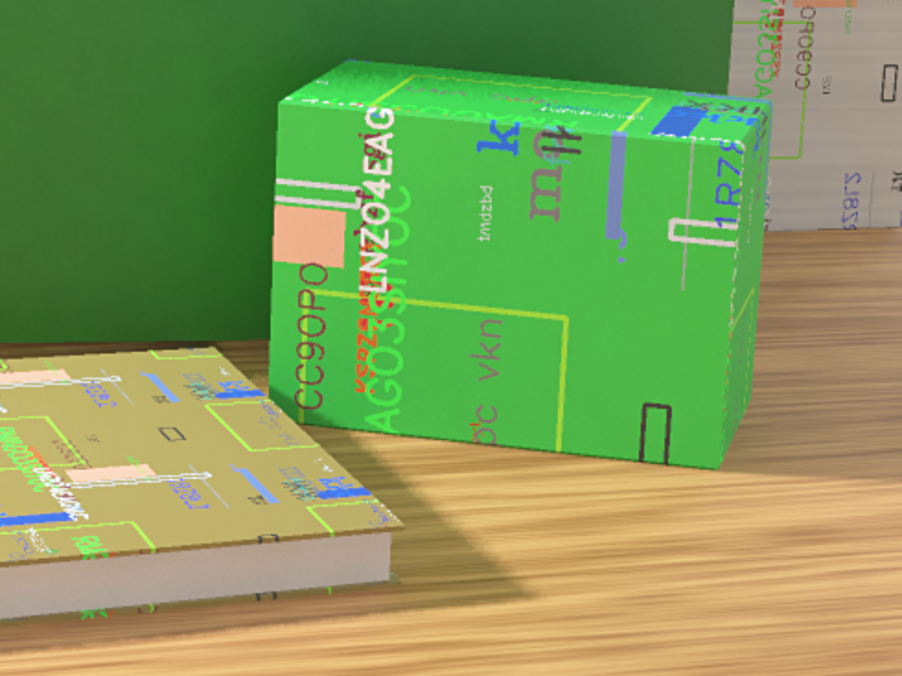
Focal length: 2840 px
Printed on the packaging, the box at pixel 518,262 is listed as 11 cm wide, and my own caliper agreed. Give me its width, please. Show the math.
Actual span ≈ 11.0 cm (as stated)
No estimate is needed, so the answer is 11.0 cm.
